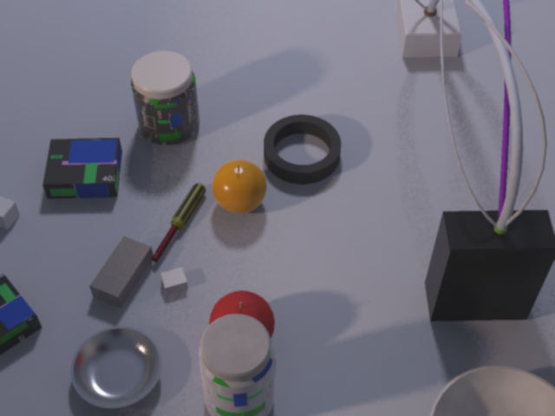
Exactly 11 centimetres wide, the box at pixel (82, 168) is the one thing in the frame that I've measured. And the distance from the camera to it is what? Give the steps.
Physical size ≈ 11.0 cm (your figure)
Endpoints: (46, 168), (120, 168)
Size in the image = 120 − 46 = 74 px
Focal length ≈ 860 px
Depth = focal length × physical size ÷ size in the image = 860 × 11.0 ÷ 74 = 127.8 cm
